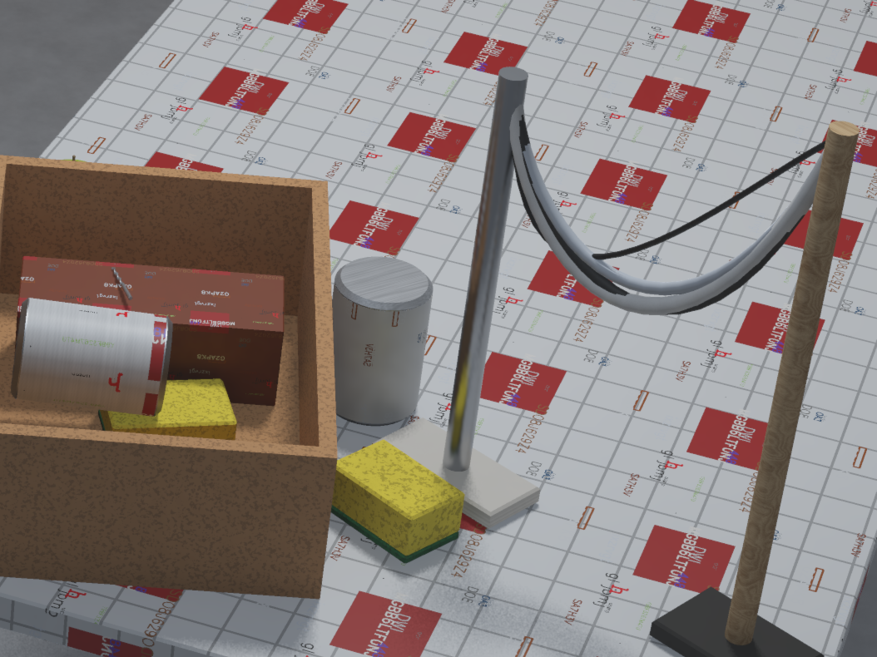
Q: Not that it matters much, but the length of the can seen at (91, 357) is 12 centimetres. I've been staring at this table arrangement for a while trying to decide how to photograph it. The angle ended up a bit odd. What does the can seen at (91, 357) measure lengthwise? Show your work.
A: Real size ≈ 12.0 cm (given)
So the length is 12.0 cm.
